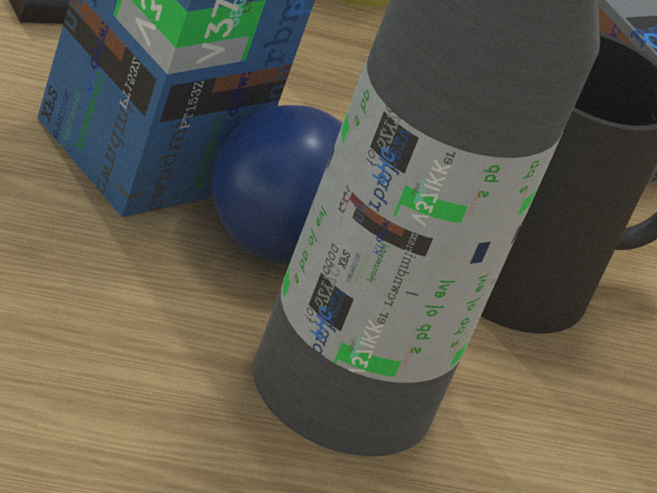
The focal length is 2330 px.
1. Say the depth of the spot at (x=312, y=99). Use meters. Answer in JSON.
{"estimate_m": 1.093}
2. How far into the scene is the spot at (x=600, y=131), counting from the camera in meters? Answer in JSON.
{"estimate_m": 0.938}
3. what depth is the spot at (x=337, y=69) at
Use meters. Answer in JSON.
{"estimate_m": 1.119}
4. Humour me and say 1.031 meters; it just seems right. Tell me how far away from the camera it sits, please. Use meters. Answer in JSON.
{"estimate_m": 1.119}
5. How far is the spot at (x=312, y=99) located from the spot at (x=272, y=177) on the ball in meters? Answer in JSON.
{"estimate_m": 0.155}
